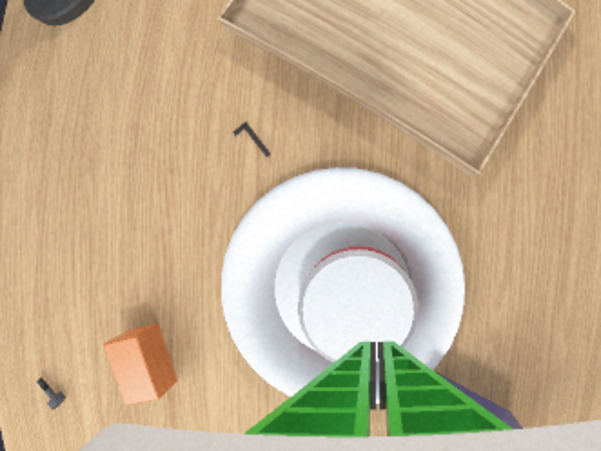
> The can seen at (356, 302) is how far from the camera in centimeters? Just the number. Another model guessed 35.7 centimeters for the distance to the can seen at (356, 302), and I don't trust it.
32.3
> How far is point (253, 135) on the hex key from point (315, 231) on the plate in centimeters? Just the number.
8.8
